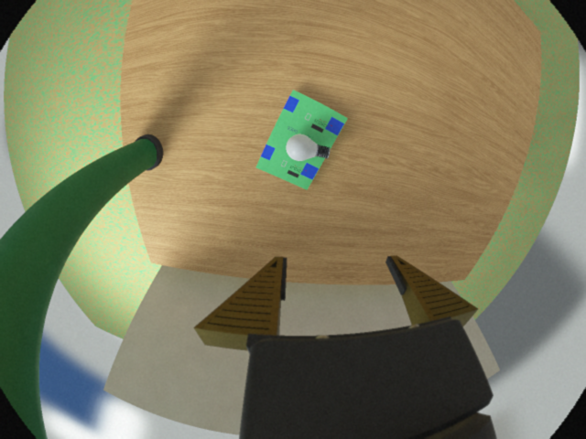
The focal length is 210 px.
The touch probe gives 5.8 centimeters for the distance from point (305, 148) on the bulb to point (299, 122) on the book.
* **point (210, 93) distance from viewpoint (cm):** 30.5
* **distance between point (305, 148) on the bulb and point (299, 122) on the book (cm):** 5.8
